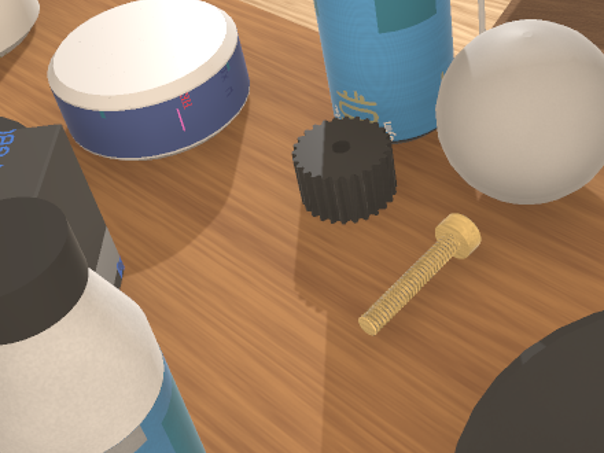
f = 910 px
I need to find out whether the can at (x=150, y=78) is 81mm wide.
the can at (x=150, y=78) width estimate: 80mm
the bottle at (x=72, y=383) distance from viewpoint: 191mm
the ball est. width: 63mm
